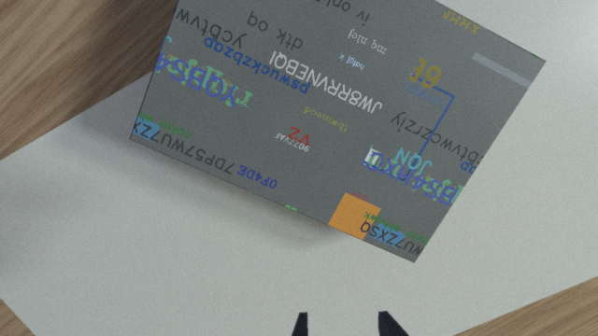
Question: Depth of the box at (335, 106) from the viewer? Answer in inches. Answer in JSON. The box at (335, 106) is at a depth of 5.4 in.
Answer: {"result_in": 5.4}

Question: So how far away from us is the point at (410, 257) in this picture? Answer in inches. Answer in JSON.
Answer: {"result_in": 6.2}

